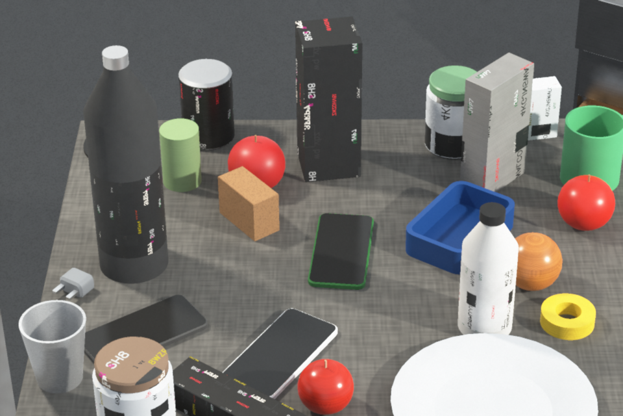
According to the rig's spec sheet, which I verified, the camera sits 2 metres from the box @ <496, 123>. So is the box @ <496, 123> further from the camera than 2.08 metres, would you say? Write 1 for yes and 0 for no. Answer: 0
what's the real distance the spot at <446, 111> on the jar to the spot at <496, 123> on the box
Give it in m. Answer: 0.1
